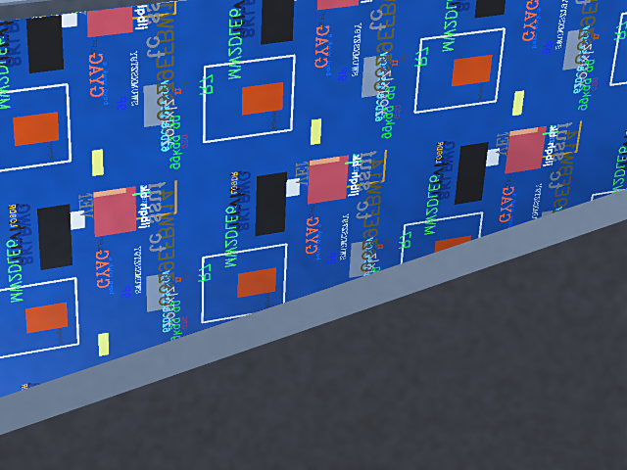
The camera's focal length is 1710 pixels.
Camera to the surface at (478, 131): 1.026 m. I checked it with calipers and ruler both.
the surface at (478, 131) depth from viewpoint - 1.026 m
